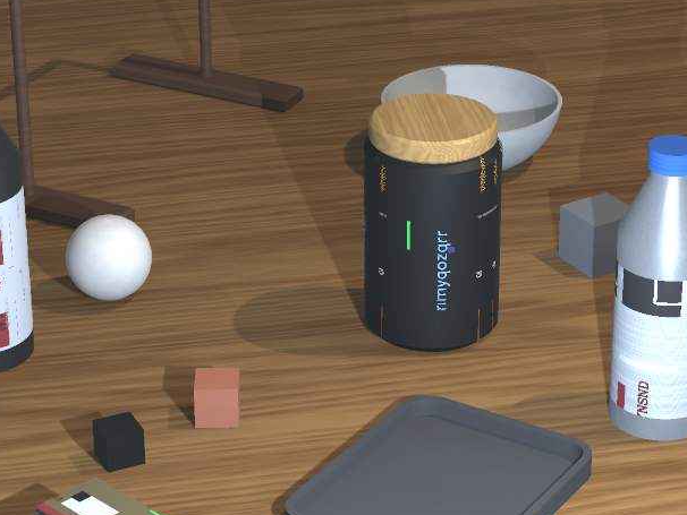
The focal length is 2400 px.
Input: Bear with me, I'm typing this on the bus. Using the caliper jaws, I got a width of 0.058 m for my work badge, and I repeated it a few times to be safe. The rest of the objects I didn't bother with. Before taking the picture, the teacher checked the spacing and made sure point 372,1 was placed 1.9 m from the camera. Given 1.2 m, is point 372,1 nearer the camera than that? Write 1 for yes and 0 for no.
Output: 0
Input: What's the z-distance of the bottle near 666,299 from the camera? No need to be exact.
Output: 1.3 m.
